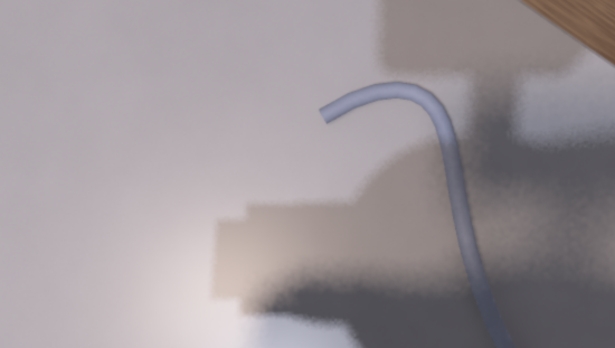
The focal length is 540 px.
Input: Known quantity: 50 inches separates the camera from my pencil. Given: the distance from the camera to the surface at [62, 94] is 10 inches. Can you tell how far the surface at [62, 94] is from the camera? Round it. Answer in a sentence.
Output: The camera is 10 inches from the surface at [62, 94].
